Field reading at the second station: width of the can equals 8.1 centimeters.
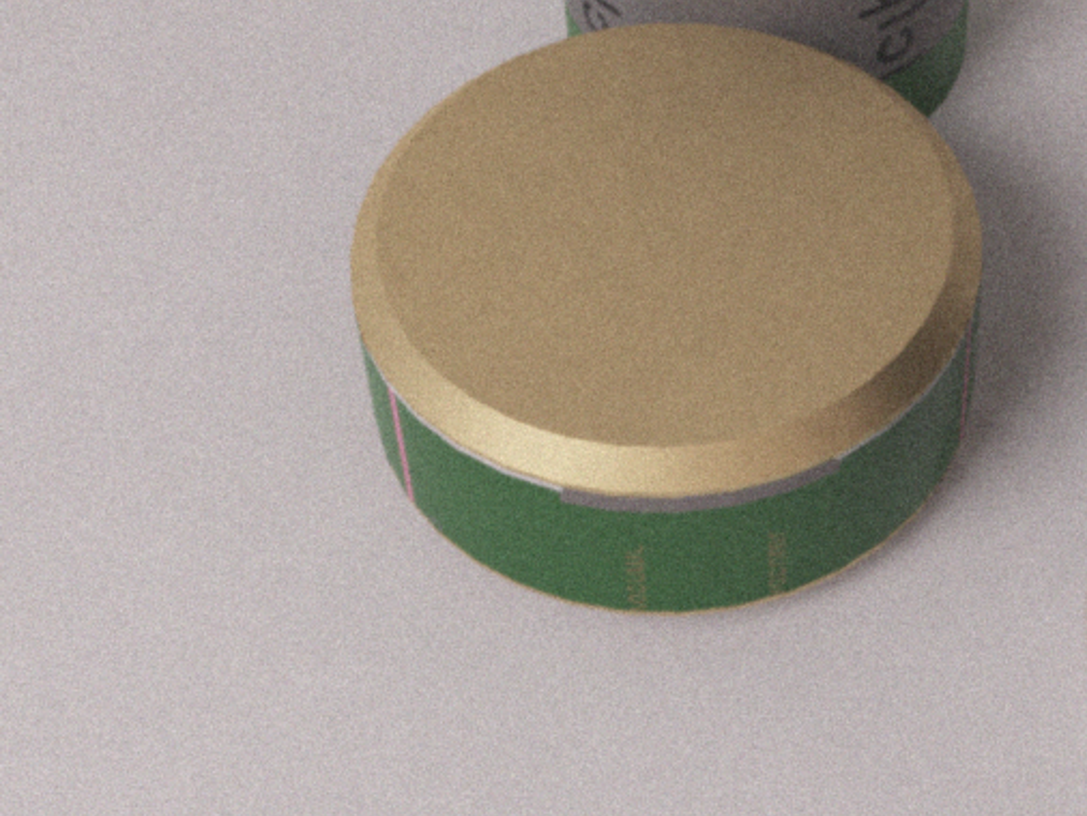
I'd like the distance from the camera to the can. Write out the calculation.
Actual size = 8.1 cm (from the question)
Endpoints: (357, 319), (978, 319)
Size in pixels = 978 - 357 = 621 px
Focal length ≈ 2660 px
Depth = focal length · actual size / size in pixels = 2660 · 8.1 / 621 = 34.7 cm
